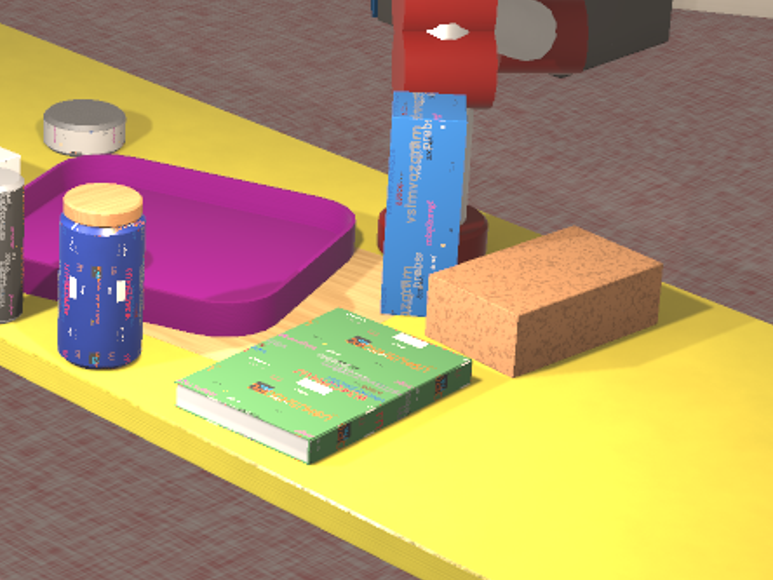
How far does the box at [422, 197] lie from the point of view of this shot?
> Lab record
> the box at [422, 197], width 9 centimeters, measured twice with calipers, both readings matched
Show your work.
Actual span ≈ 9.0 cm (as stated)
Edge pixels: (386, 202), (459, 207)
Apparent span = √((459 - 386)² + (207 - 202)²) = 73 px
Focal length ≈ 2960 px
Depth = focal length × actual span / apparent span = 2960 × 9.0 / 73 = 364.9 cm
